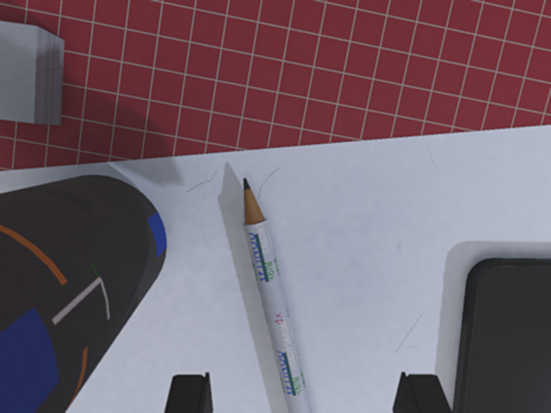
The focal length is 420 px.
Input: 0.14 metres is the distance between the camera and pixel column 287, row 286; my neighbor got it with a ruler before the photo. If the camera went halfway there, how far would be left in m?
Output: 0.07 metres
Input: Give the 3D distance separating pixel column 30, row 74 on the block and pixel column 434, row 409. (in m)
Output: 0.126 metres
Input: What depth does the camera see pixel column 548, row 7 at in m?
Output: 0.13 metres
